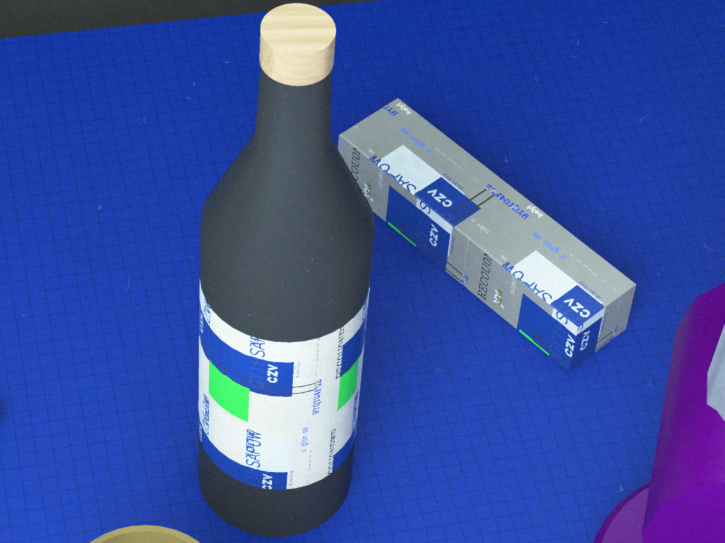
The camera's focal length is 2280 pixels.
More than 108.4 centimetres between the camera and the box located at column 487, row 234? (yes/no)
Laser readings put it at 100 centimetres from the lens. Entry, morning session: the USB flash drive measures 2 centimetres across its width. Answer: No.
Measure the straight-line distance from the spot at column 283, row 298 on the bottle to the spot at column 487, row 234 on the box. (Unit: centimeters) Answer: 20.6 centimetres.
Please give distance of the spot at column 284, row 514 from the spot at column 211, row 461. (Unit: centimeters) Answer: 3.6 centimetres.
